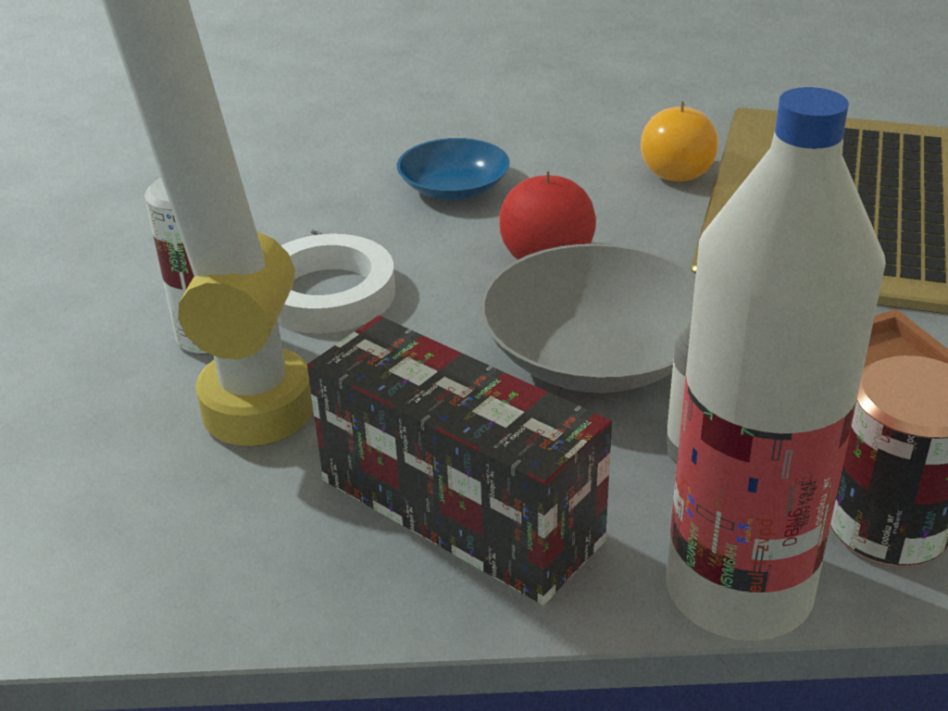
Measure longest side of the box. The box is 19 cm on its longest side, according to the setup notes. 19 cm
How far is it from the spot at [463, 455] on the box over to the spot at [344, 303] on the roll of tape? 25.4 cm
